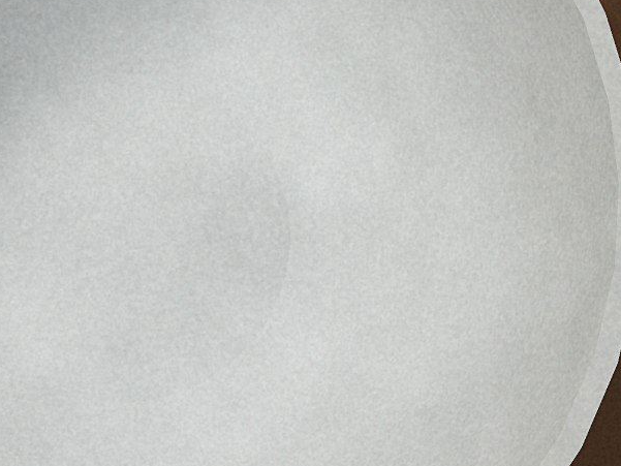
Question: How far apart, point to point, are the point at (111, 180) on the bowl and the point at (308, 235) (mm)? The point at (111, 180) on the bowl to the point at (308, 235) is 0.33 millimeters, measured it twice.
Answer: I think there's been a mix-up: it looks like 31 millimeters, not 0.33 millimeters.

